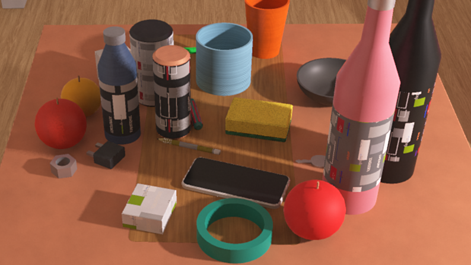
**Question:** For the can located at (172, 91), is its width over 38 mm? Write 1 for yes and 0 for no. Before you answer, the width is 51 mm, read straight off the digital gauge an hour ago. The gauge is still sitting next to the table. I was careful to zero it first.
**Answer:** 1.

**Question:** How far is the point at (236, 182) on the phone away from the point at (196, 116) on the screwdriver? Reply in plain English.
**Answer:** 160 mm

